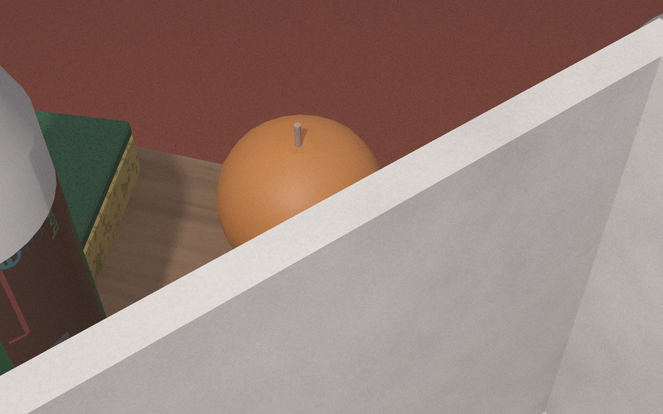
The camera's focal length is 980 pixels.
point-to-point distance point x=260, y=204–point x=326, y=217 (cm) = 15.9
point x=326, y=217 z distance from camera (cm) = 18.9
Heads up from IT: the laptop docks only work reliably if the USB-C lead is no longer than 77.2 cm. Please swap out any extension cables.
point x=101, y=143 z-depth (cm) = 39.5
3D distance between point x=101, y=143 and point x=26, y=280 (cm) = 14.1
